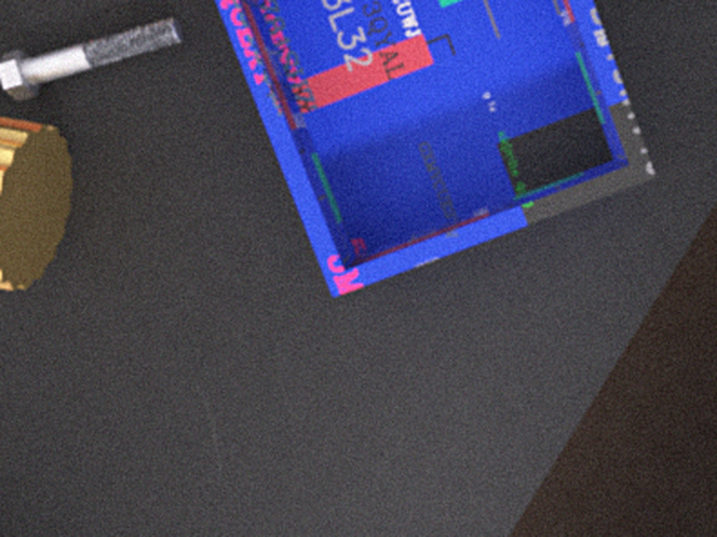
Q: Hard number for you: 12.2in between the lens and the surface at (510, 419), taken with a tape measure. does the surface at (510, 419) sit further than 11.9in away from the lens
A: Yes.
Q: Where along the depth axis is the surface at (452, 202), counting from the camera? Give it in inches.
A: Around 11.7in.
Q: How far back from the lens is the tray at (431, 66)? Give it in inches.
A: Around 11.4in.
